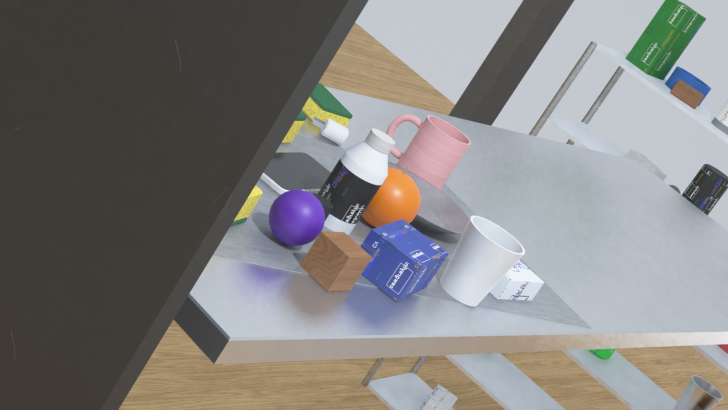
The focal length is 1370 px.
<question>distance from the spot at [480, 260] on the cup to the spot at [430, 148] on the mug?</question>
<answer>0.31 m</answer>
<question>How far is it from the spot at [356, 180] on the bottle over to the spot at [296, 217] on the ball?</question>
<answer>0.14 m</answer>
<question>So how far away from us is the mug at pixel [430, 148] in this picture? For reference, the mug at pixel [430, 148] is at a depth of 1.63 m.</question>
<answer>1.63 m</answer>
